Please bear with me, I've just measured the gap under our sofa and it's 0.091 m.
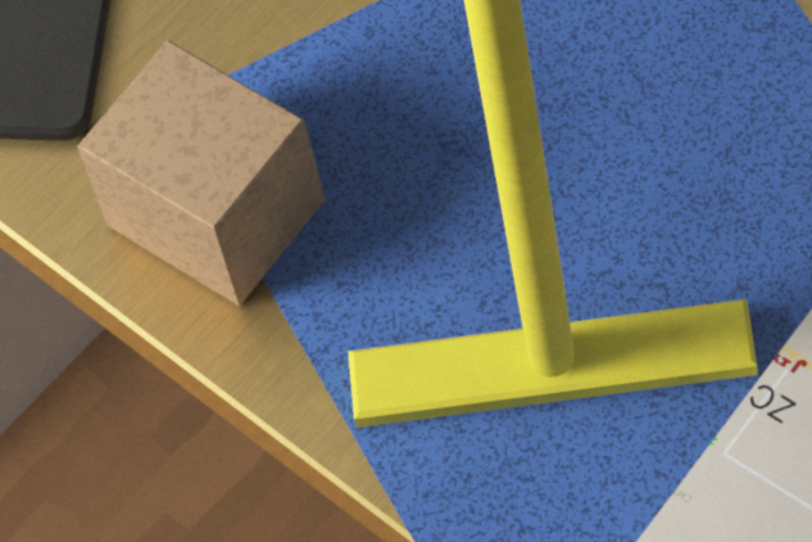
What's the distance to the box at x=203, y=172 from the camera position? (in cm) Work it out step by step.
Real span ≈ 9.3 cm
Edges: (106, 112), (299, 229)
Span in pixels = √((299 - 106)² + (229 - 112)²) = 226 px
Focal length ≈ 3650 px
Depth = focal length · real span / span in pixels = 3650 · 9.3 / 226 = 150.2 cm
